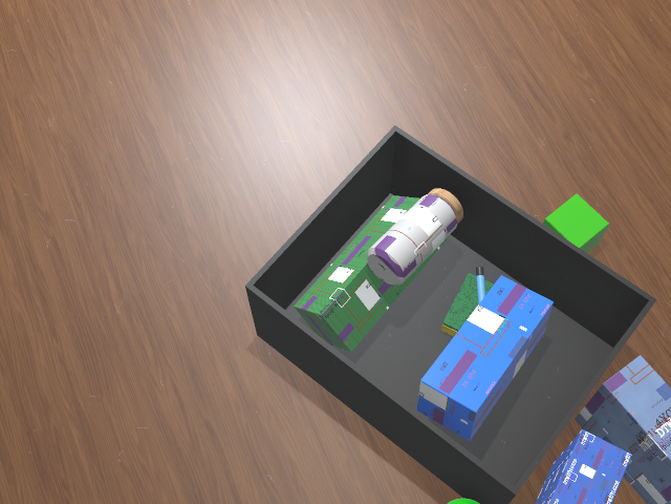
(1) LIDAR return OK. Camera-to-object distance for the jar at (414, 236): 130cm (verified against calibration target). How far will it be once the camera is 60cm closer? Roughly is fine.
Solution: Going by the figure you gave, it's 70cm.
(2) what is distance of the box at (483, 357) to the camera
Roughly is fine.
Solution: The camera is 125cm from the box at (483, 357).
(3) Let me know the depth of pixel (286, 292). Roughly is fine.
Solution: The camera is 139cm from pixel (286, 292).
